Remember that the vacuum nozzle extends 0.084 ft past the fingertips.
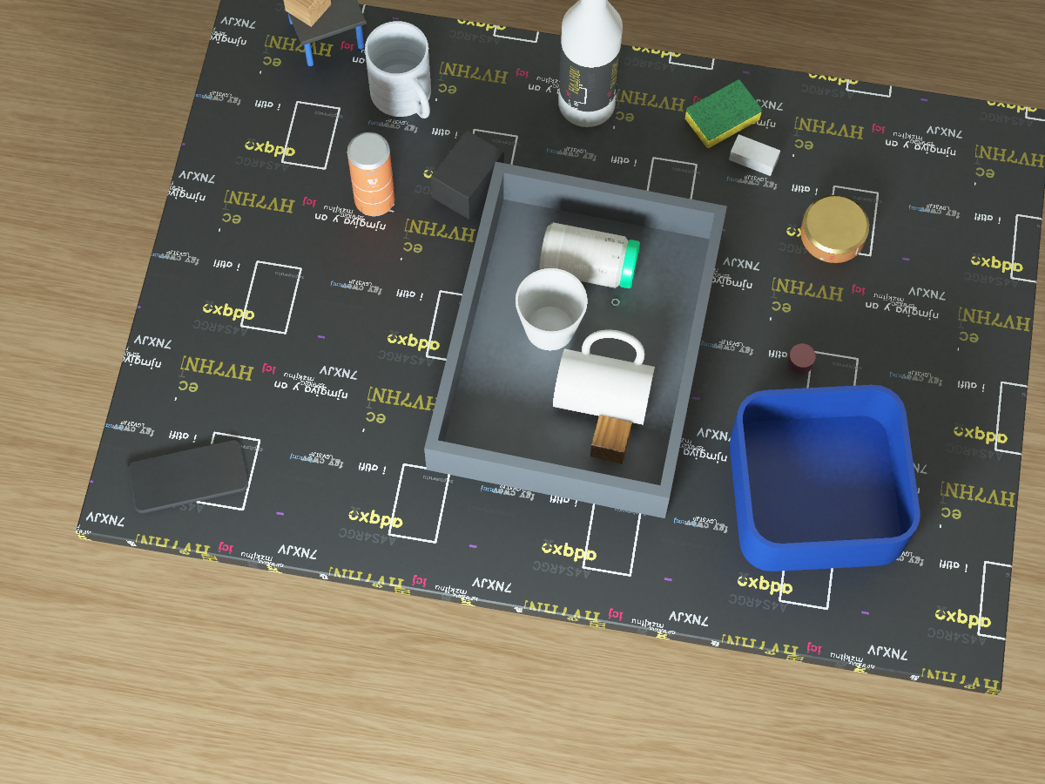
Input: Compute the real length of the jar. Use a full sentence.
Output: The longest visible dimension of the jar is 0.4 ft.
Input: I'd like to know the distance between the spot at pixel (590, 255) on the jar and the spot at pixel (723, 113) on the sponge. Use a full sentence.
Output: Going straight from the spot at pixel (590, 255) on the jar to the spot at pixel (723, 113) on the sponge covers 1 ft.
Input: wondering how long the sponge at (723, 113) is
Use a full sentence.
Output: The overall length of the sponge at (723, 113) works out to 0.3 ft.
